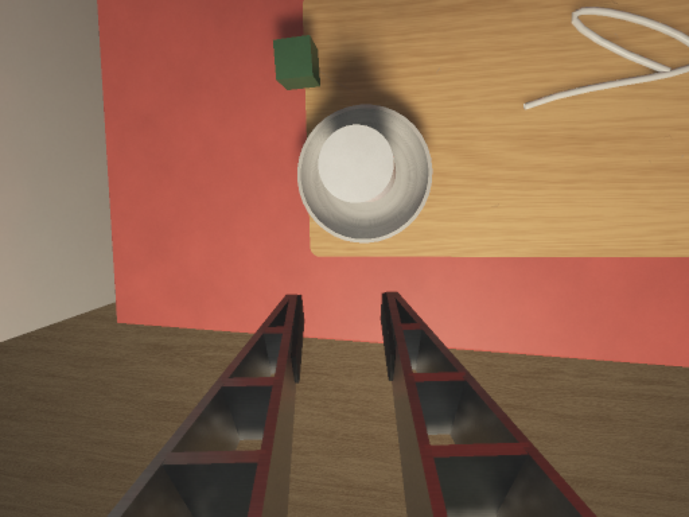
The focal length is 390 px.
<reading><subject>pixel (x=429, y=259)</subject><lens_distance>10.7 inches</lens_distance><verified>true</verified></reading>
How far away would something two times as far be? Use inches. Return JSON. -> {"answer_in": 21.4}
